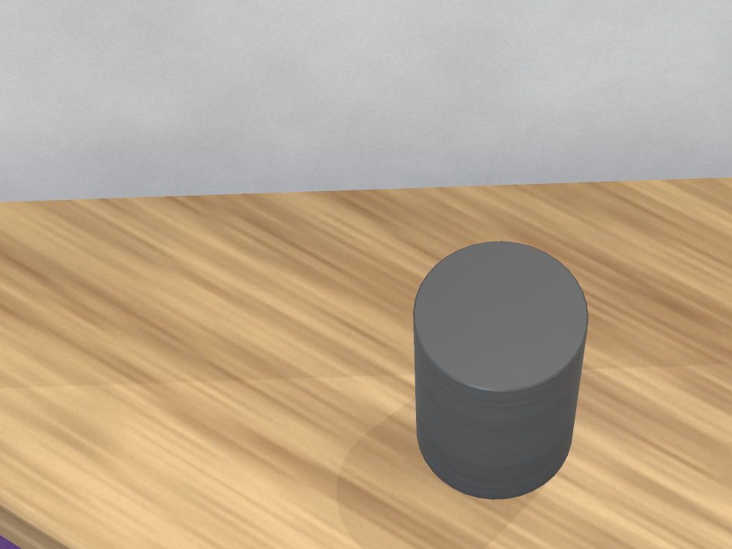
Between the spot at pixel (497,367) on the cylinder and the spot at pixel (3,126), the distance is 138 mm.
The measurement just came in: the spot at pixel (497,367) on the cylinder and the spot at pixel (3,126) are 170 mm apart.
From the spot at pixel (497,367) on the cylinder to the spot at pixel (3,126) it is 170 mm.
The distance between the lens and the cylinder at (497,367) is 432 mm.
